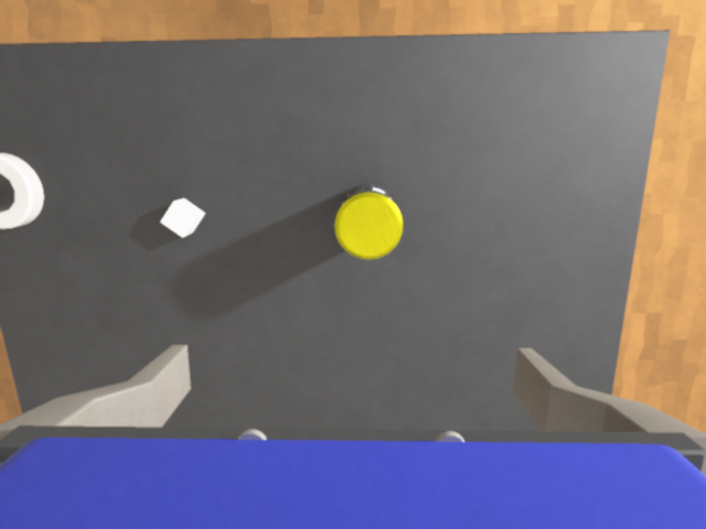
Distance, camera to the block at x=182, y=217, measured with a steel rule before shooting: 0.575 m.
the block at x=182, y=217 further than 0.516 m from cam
Yes
